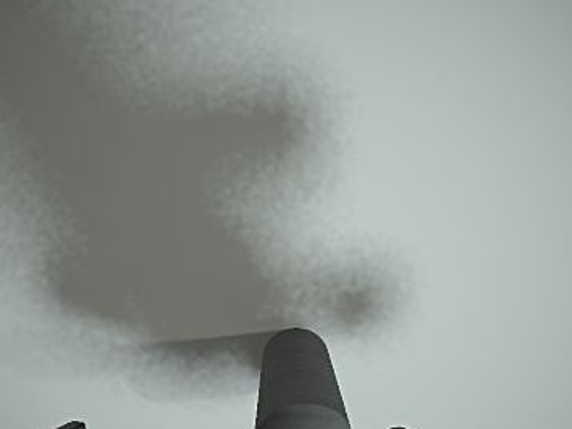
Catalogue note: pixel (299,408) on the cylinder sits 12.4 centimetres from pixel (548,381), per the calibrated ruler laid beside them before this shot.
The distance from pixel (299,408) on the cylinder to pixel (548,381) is 12.4 centimetres.
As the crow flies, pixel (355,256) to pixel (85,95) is 10.6 centimetres.
